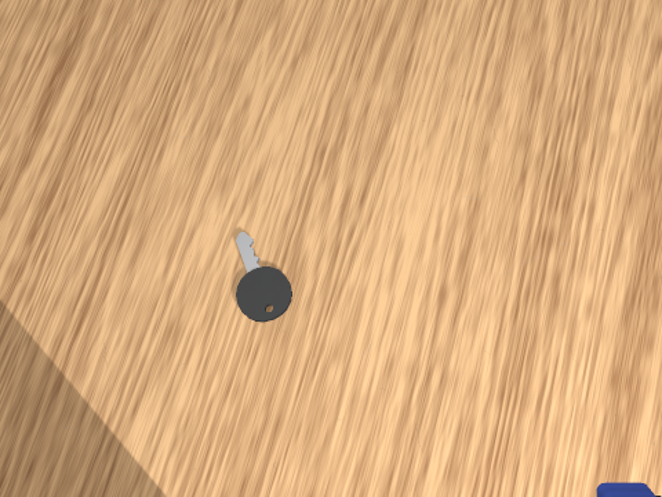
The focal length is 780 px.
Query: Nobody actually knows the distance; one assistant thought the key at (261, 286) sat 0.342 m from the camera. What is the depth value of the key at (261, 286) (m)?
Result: 0.385 m
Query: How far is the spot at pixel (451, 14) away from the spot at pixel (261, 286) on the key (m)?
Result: 0.181 m
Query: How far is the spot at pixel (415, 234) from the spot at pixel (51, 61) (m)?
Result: 0.232 m
